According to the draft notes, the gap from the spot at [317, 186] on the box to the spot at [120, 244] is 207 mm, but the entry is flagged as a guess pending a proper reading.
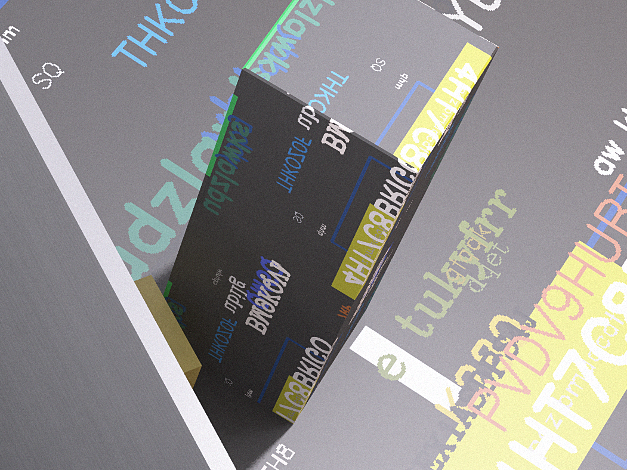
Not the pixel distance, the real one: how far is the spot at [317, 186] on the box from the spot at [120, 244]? about 188 mm
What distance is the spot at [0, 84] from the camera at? about 814 mm
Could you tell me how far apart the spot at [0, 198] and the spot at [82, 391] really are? about 77 mm
